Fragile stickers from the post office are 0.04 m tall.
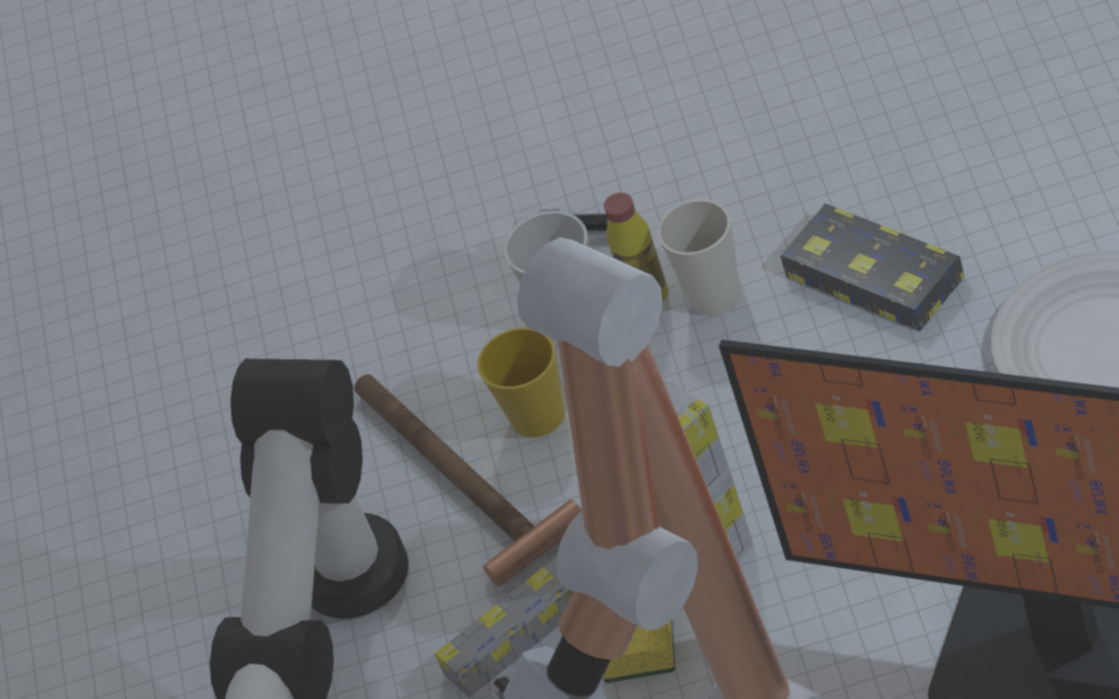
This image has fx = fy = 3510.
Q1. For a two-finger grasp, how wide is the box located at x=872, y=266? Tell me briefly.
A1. Roughly 0.09 m.

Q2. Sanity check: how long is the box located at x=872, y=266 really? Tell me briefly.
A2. 0.17 m end to end.

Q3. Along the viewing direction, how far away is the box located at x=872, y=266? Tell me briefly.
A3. The depth is 3.55 m.

